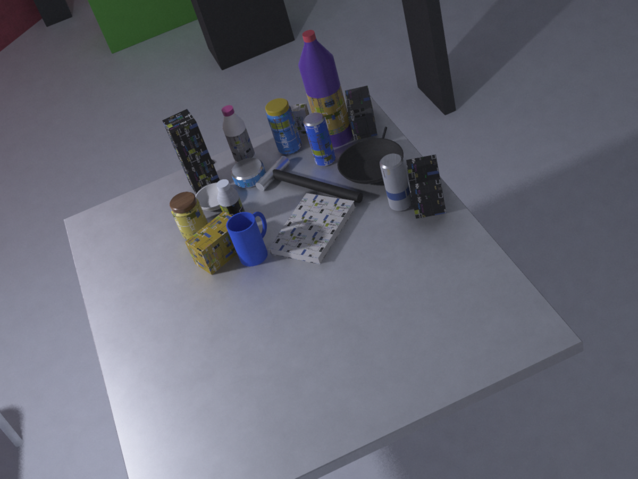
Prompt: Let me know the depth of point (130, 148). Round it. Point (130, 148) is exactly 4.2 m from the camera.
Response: 4.2 m

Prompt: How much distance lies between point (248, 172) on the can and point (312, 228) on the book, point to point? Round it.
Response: around 0.3 m

